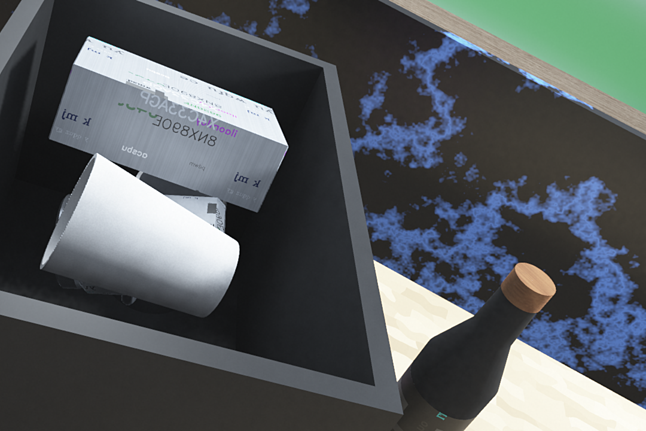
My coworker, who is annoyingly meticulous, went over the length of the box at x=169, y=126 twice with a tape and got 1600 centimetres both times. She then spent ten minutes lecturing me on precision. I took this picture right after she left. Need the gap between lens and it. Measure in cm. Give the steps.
1600 centimetres can't be right, so I'll go by the picture.
Physical size ≈ 15.8 cm
Endpoints: (65, 86), (280, 163)
Size in the image = √((280 - 65)² + (163 - 86)²) = 228 px
Focal length ≈ 730 px
Distance from the camera = focal length · physical size / size in the image = 730 · 15.8 / 228 = 50.6 cm
